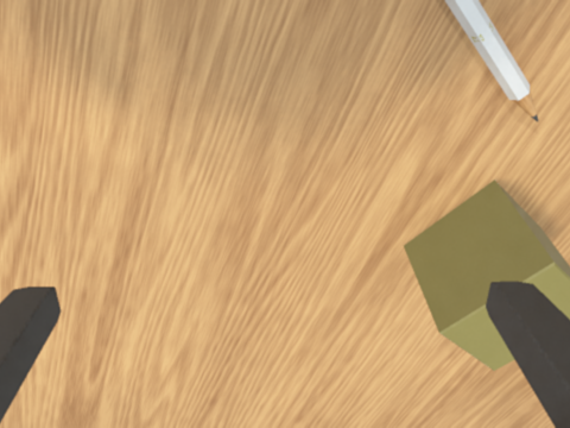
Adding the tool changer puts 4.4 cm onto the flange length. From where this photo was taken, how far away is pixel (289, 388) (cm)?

about 26.9 cm

